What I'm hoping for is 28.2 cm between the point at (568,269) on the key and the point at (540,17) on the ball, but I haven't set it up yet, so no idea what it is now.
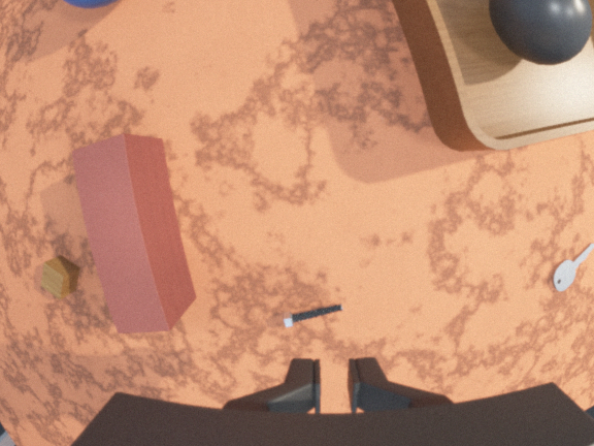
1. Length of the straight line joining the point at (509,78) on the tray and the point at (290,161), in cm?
15.5
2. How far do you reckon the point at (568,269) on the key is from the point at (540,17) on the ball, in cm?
18.2
